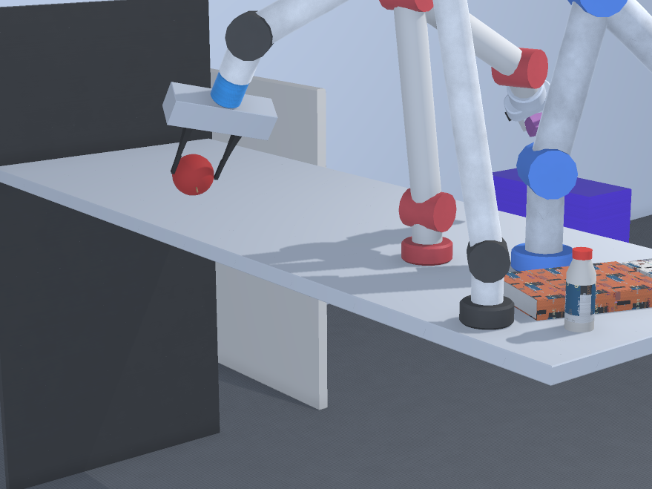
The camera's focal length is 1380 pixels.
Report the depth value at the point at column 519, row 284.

2.22 m

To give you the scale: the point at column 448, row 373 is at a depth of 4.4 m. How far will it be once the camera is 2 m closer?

2.4 m

